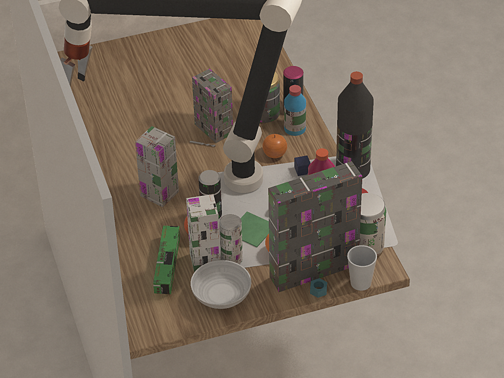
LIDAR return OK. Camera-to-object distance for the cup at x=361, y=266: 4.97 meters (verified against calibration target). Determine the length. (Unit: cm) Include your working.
Distance from the camera = 497.0 cm (given)
Opposite edges: (362, 245), (362, 290)
Apparent size = 290 − 245 = 45 px
Focal length ≈ 1530 px
Actual size = distance from the camera × apparent size ÷ focal length = 497.0 × 45 ÷ 1530 = 14.6 cm
